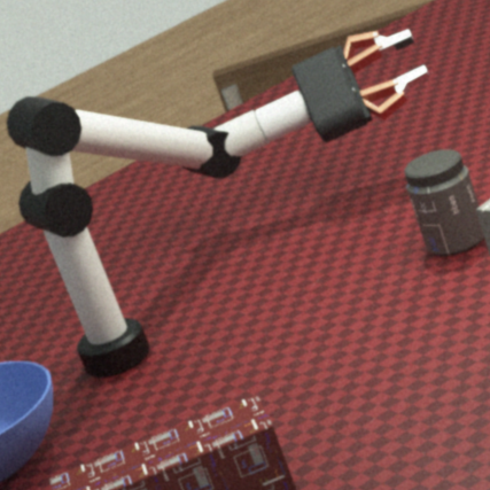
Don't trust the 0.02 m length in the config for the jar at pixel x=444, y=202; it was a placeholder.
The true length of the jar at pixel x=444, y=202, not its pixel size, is 0.11 m.
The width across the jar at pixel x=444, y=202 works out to 0.07 m.
